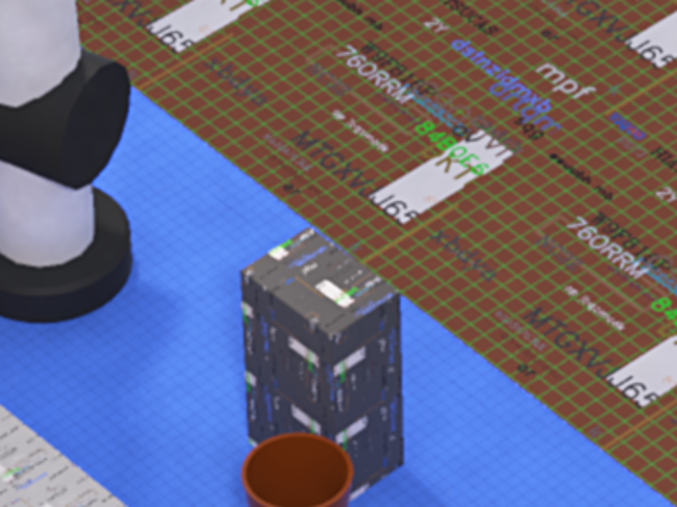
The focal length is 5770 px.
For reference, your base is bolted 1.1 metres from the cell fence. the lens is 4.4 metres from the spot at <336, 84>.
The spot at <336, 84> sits 4.4 metres from the camera.
